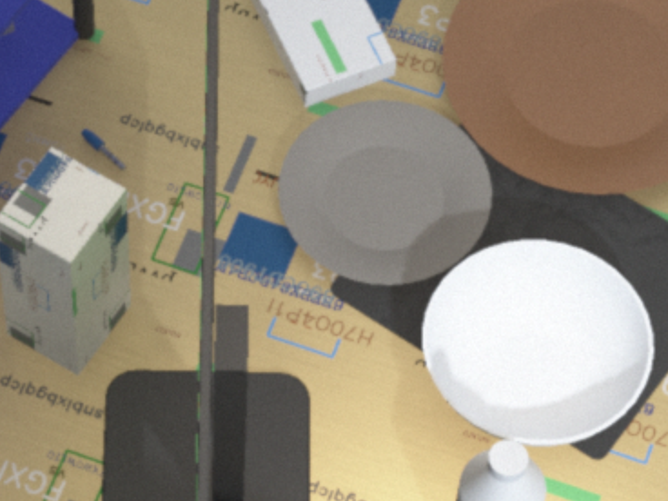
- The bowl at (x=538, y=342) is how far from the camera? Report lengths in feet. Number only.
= 8.9
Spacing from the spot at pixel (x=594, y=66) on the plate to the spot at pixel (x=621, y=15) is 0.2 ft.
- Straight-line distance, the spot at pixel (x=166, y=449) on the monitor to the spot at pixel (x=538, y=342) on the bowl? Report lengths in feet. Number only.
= 1.1
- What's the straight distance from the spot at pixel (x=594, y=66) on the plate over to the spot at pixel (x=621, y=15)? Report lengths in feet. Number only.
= 0.2
